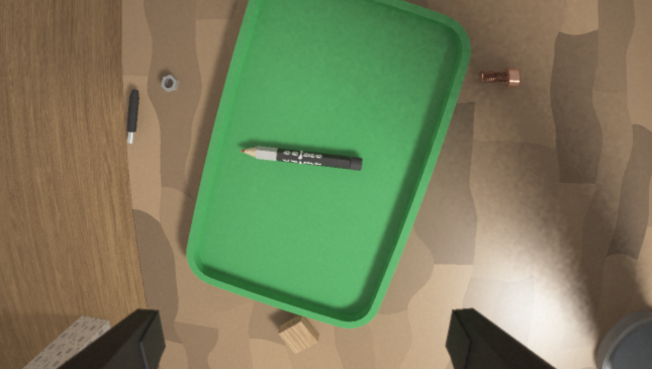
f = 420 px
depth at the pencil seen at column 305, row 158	13 inches
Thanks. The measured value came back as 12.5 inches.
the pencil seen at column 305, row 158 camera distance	12.5 inches
